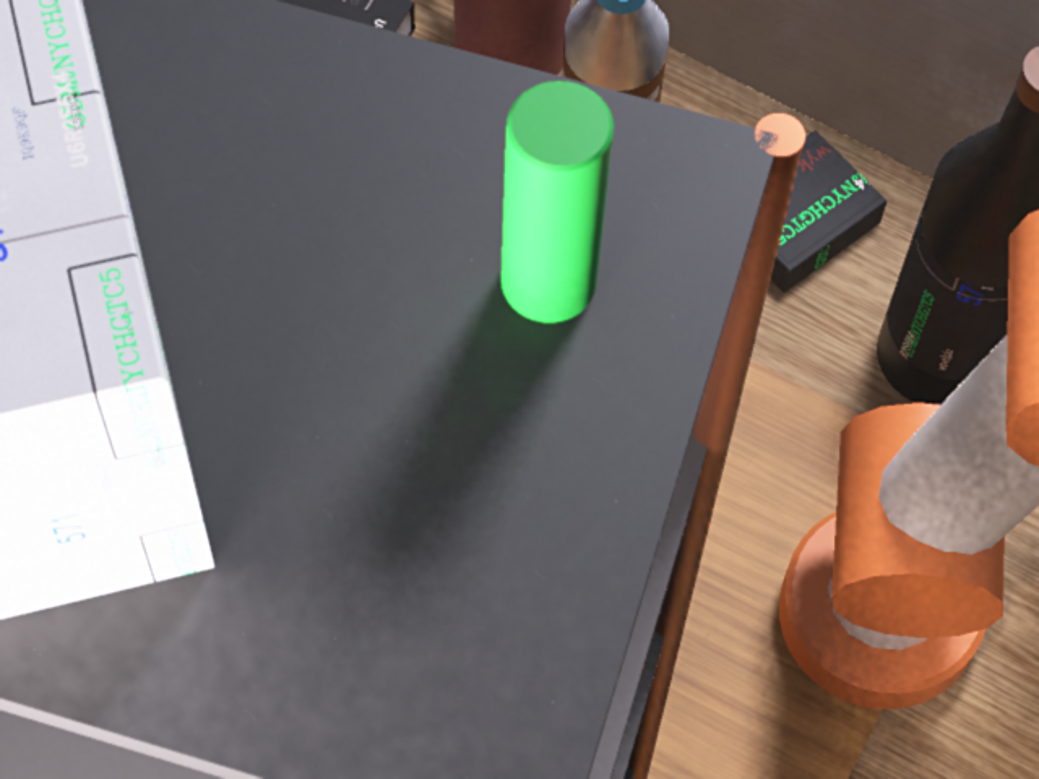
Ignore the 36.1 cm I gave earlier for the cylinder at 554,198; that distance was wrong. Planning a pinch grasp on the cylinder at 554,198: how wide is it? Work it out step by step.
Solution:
Distance from the camera ≈ 53.4 cm
Edges: (505, 200), (604, 203)
Span in pixels = √((604 − 505)² + (203 − 200)²) = 99 px
Focal length ≈ 2320 px
True span = distance from the camera × span in pixels / focal length = 53.4 × 99 / 2320 = 2.3 cm
